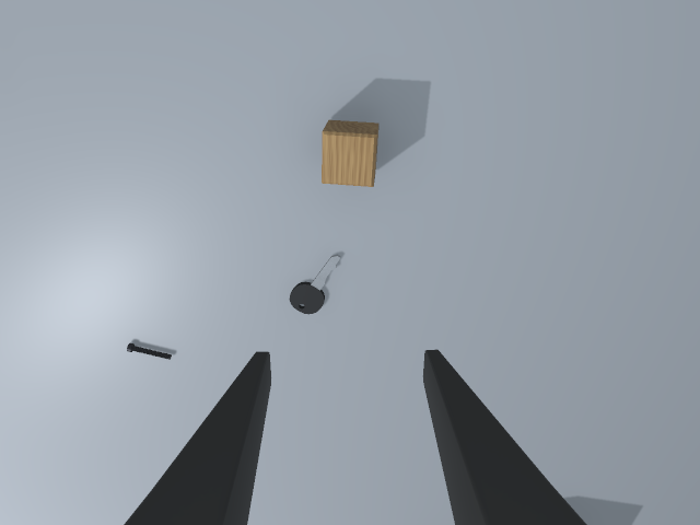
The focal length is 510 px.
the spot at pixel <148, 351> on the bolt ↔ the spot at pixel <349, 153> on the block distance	0.214 m.
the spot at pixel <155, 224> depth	0.315 m.
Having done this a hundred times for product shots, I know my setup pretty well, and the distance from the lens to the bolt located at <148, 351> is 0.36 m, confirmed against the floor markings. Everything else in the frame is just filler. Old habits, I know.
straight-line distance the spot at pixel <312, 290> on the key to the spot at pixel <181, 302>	0.092 m.
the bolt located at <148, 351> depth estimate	0.36 m.
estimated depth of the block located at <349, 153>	0.254 m.
